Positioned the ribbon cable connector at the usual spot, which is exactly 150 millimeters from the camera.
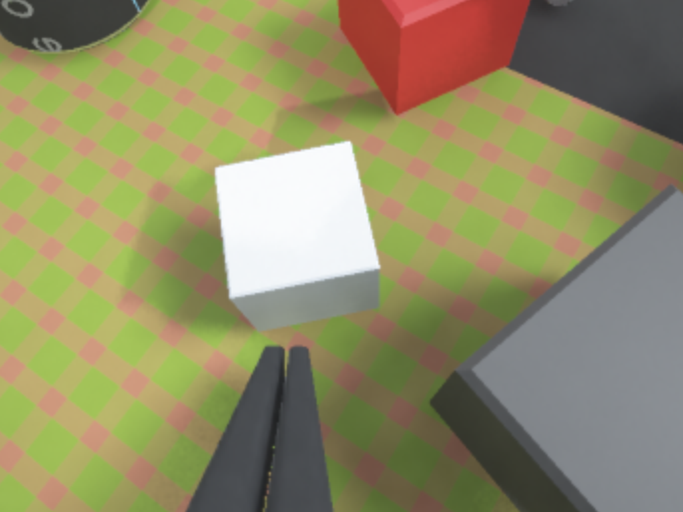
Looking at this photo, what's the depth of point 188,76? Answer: 156 millimeters.
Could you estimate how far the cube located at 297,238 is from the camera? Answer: 105 millimeters.
